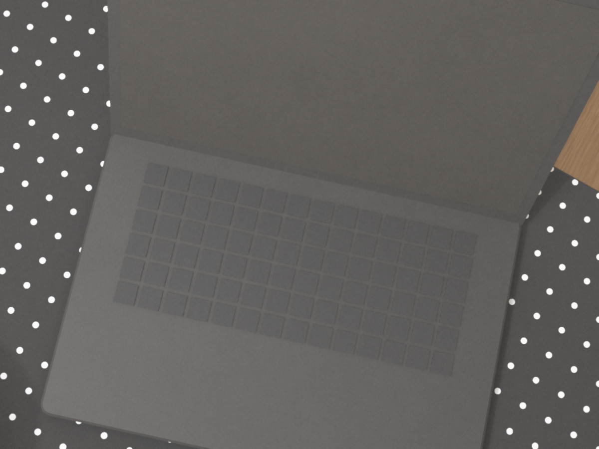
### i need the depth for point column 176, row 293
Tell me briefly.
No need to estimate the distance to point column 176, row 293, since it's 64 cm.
Depth: 64 cm.

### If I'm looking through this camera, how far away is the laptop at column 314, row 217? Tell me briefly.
65 cm.

